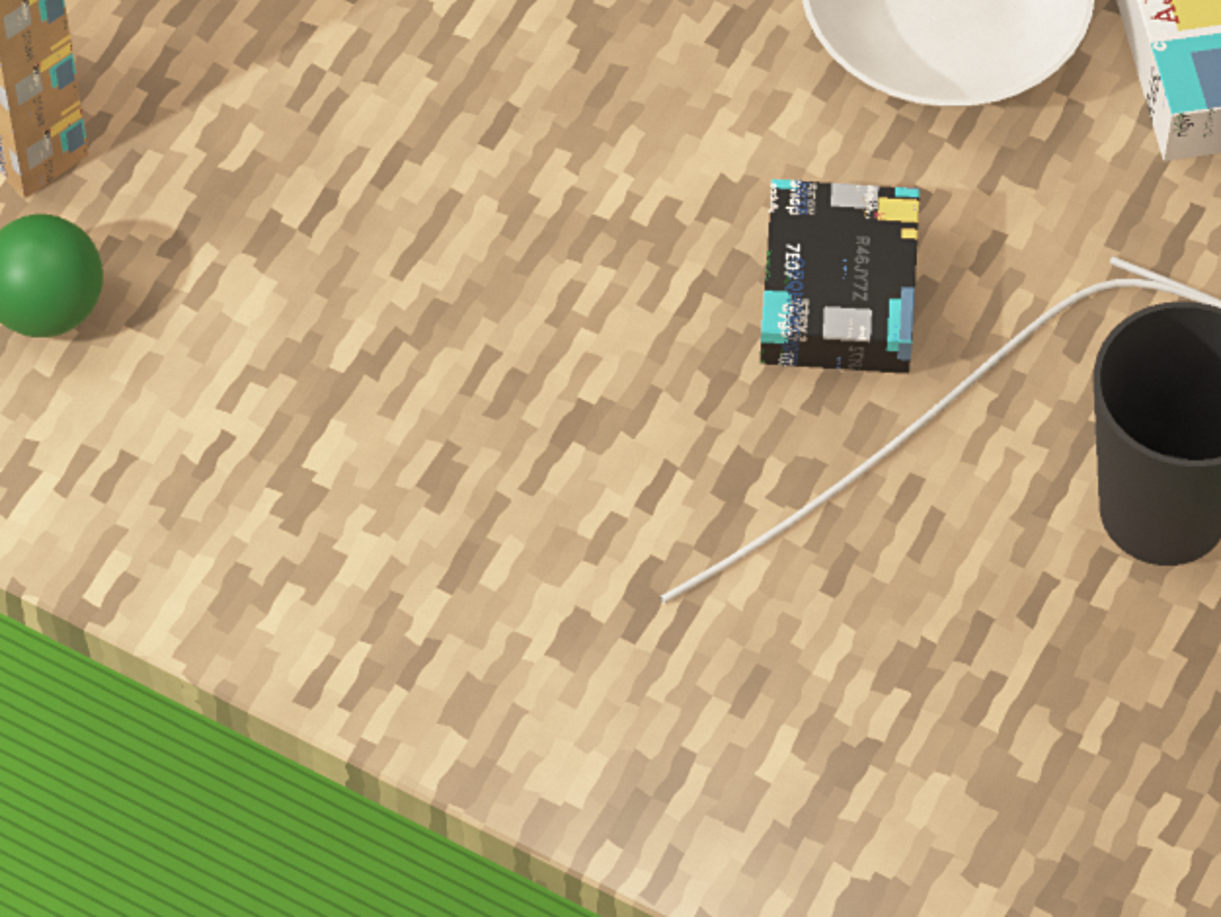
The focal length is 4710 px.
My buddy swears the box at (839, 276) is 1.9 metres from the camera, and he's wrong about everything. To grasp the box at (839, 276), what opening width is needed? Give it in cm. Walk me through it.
Depth ≈ 216.7 cm
Edges: (765, 271), (913, 281)
Size in pixels = sqrt((913 - 765)^2 + (281 - 271)^2) = 148 px
True size = depth * size in pixels / focal length = 216.7 * 148 / 4710 = 6.8 cm
